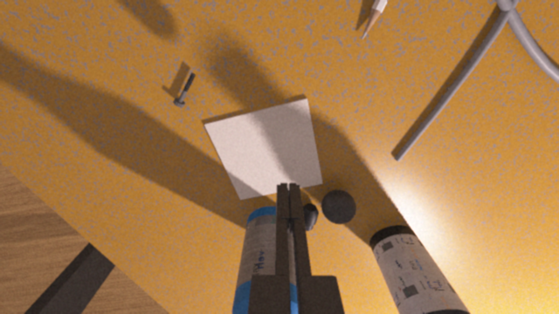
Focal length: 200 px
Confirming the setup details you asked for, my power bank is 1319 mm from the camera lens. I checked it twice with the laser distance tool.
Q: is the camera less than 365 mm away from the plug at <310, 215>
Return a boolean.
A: true
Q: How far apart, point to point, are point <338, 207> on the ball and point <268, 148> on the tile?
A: 99 mm
